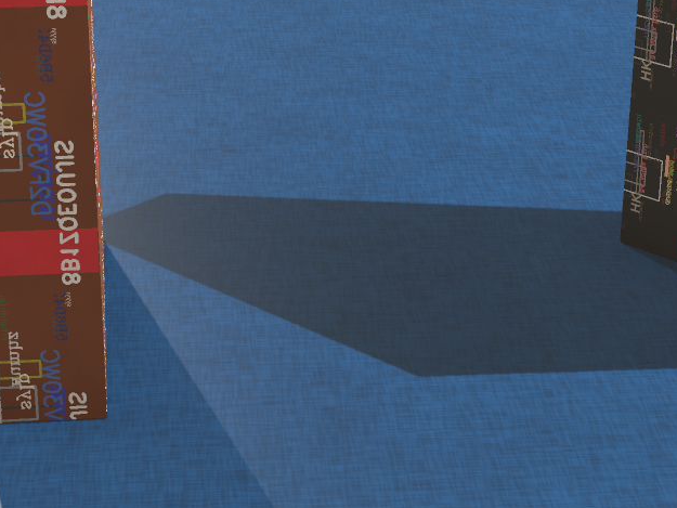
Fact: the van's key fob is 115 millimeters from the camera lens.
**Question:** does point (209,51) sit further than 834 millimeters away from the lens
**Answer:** Yes

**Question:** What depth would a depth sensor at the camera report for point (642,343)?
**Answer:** About 957 millimeters

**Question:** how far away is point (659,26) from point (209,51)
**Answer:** About 418 millimeters

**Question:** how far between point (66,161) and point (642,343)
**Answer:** About 297 millimeters

